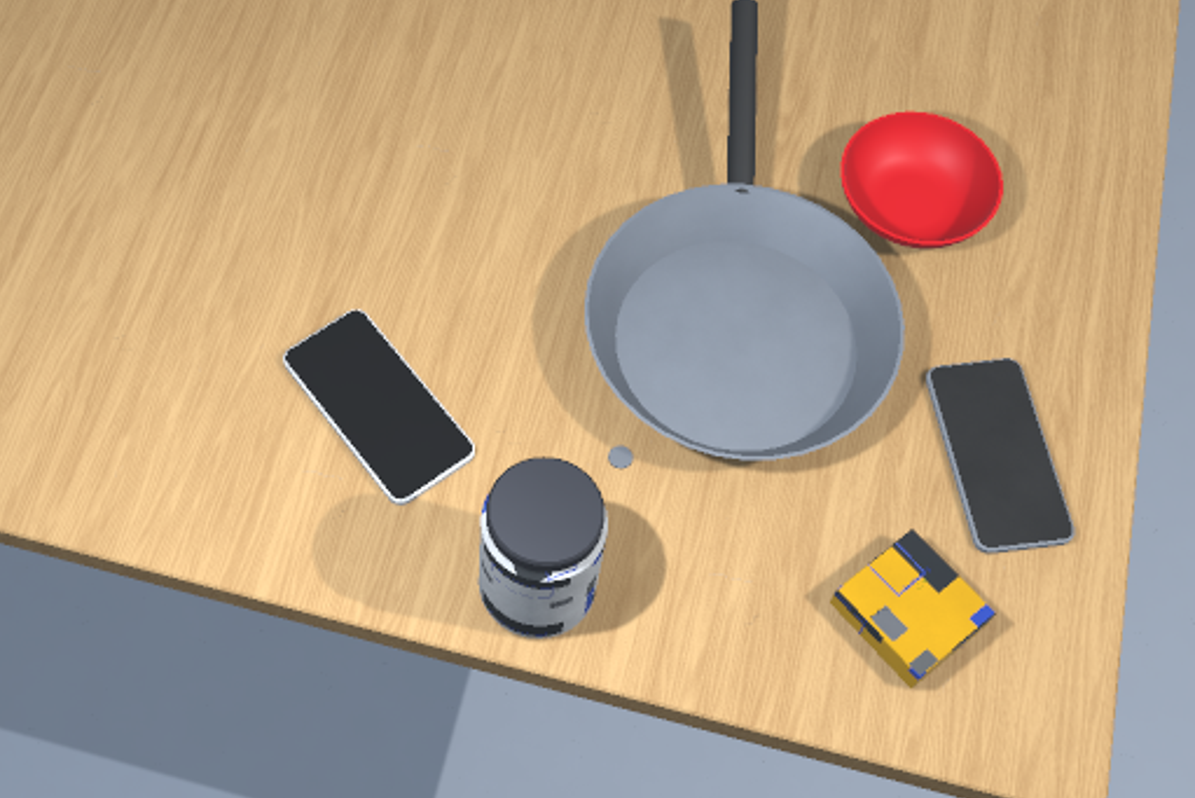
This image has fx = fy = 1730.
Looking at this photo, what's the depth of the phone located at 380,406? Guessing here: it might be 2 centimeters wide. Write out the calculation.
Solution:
Physical size ≈ 7.6 cm
Edges: (339, 436), (416, 375)
Size in the image = √((416 − 339)² + (436 − 375)²) = 98 px
Depth = focal length × physical size ÷ size in the image = 1730 × 7.6 ÷ 98 = 134.2 cm
